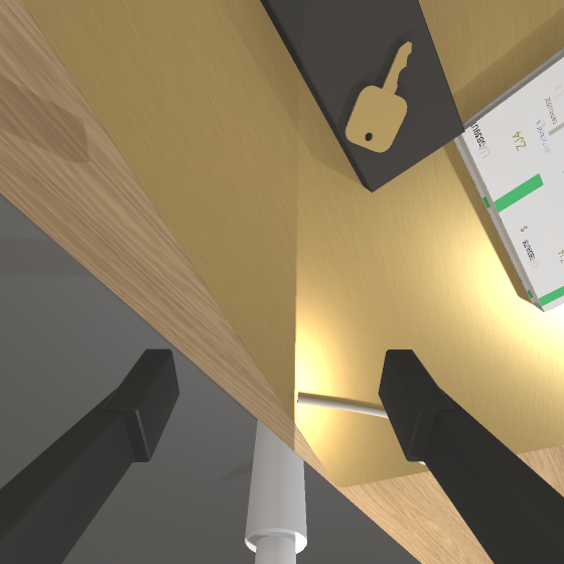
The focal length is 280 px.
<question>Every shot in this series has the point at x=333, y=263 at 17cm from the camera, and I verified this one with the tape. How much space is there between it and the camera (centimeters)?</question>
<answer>17cm.</answer>
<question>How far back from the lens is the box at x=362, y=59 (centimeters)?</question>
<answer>10.7cm.</answer>
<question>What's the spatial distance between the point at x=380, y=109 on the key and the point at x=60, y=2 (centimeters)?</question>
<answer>I get 14.1cm.</answer>
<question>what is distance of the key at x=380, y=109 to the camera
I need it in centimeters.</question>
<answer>Depth: 11.2cm.</answer>
